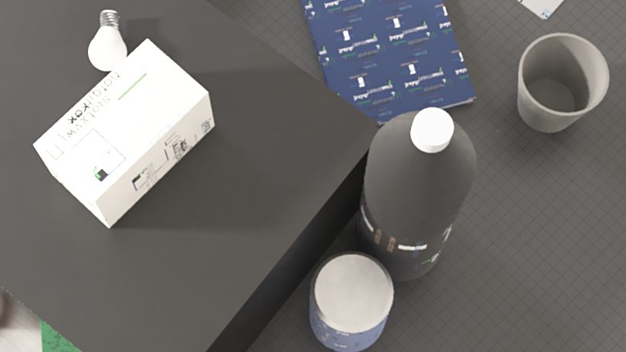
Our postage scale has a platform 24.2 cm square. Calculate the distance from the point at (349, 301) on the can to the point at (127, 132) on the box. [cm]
25.5 cm
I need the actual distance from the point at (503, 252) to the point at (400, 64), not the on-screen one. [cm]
22.2 cm
